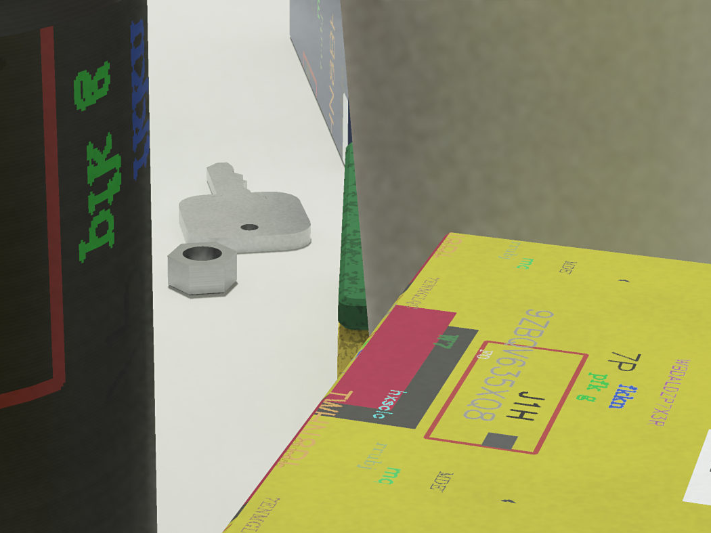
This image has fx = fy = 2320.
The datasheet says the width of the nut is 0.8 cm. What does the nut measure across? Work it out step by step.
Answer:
True size: about 0.8 cm (from the question)
There's nothing to calculate: the width is 0.8 cm.
